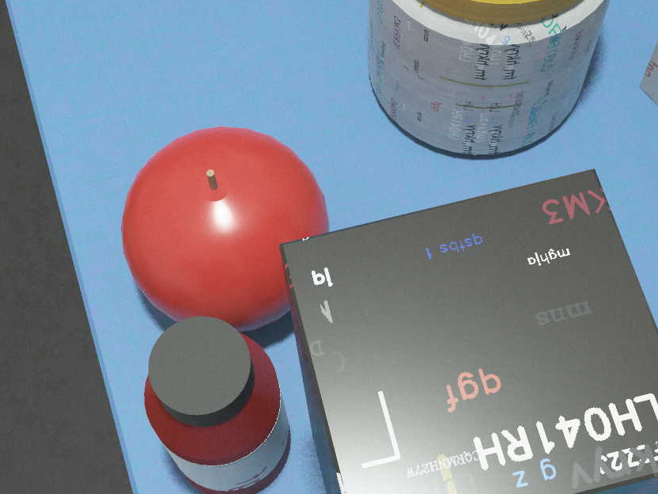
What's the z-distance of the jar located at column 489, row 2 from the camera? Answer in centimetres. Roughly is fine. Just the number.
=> 36
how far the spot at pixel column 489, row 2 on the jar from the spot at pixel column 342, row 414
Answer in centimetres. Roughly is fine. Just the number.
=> 18
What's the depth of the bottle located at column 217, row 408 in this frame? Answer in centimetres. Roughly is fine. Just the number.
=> 32
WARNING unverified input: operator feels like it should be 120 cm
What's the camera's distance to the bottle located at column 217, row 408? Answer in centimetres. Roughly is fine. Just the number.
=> 32
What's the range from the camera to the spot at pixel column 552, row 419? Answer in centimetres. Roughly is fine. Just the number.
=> 24
